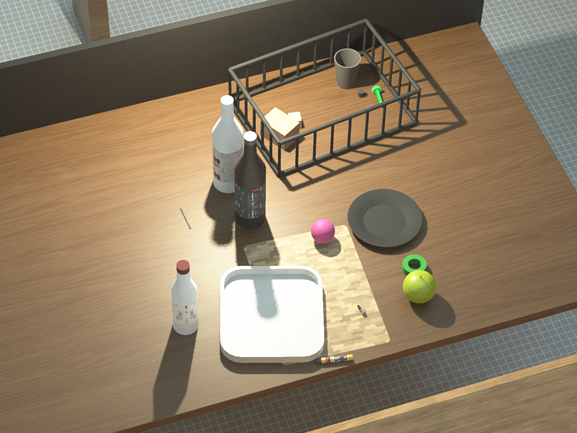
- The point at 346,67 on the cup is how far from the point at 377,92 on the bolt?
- 0.11m.
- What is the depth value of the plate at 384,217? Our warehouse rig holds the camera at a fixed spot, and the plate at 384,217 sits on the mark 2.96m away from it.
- 2.96m.
